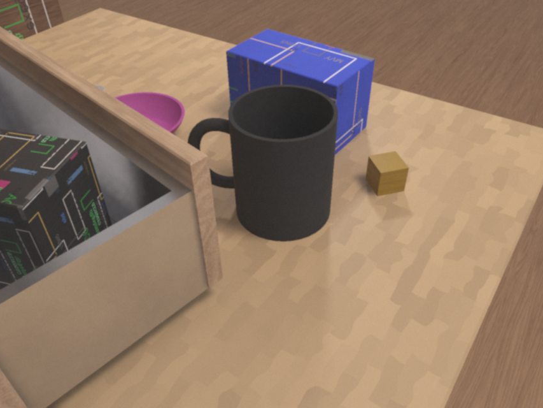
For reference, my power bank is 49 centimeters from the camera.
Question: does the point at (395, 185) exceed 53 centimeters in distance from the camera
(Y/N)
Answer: N

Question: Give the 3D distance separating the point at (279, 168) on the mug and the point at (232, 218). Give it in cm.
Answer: approx. 8 centimeters

